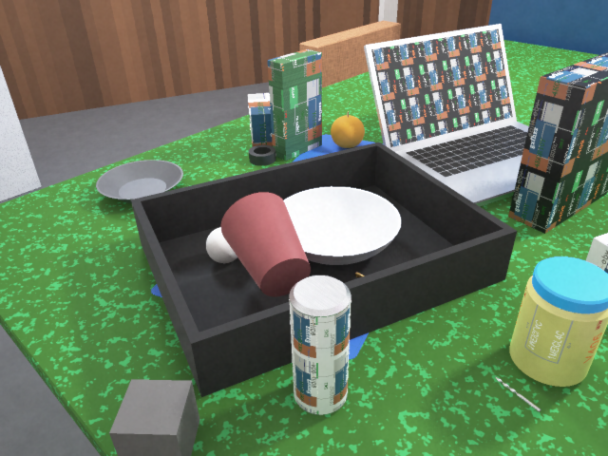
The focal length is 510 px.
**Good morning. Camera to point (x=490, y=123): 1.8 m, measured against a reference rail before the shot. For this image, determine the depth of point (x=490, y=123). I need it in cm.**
180 cm

